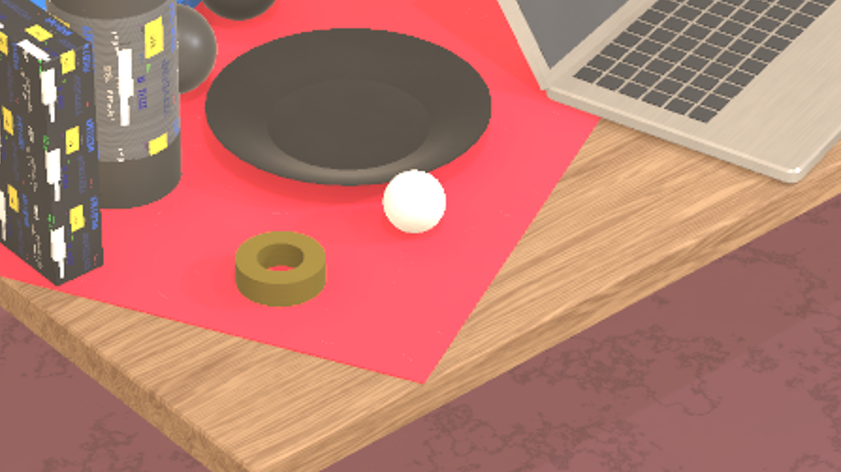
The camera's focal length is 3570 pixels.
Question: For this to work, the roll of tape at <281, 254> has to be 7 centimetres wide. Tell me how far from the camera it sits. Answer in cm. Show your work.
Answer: True span: about 5.9 cm
Edges: (236, 268), (324, 268)
Apparent span = 324 - 236 = 88 px
Depth = focal length * true span / apparent span = 3570 * 5.9 / 88 = 239.4 cm
